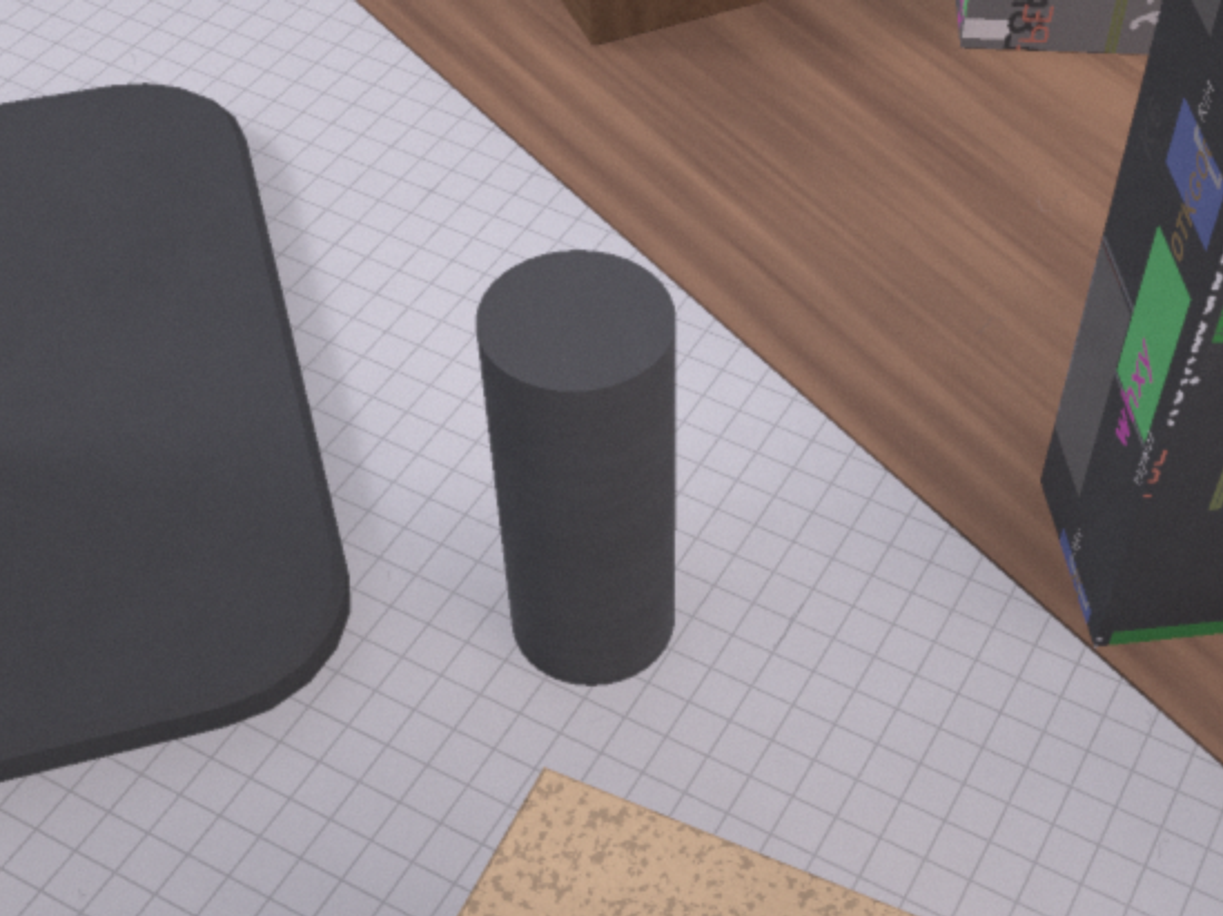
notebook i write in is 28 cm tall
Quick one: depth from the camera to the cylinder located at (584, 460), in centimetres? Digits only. 25.9
